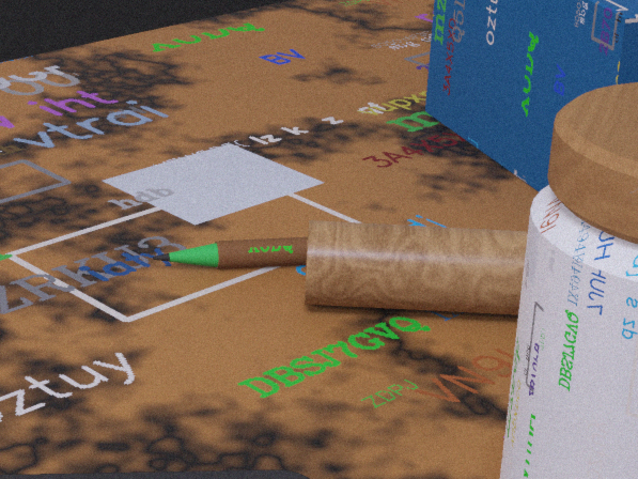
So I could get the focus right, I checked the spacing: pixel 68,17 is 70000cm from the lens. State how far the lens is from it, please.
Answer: About 331.7cm, going by the photo. Is 70000cm a typo?
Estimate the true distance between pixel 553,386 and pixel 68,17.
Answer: Close to 310.4cm.
